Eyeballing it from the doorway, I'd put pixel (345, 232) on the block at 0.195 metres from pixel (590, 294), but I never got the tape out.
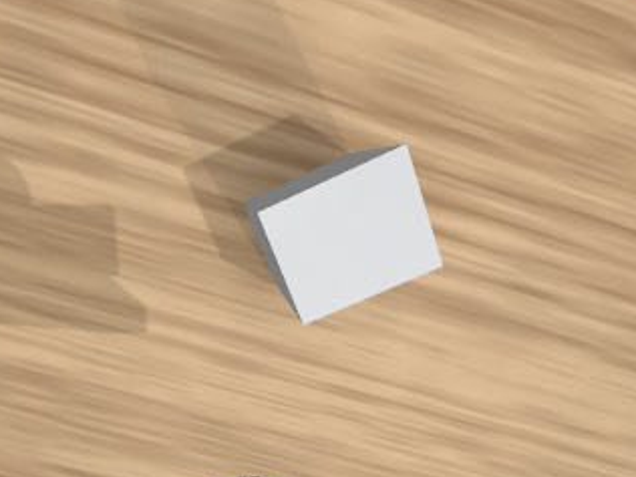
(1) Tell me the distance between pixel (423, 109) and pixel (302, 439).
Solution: Straight line: 0.123 metres.
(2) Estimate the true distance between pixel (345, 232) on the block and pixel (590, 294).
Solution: approx 0.115 metres
